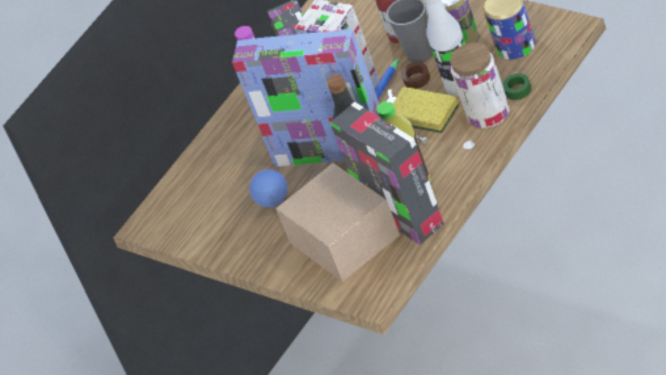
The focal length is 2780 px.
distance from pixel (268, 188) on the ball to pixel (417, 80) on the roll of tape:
0.36 metres
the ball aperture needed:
0.06 metres
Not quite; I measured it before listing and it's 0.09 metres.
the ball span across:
0.09 metres
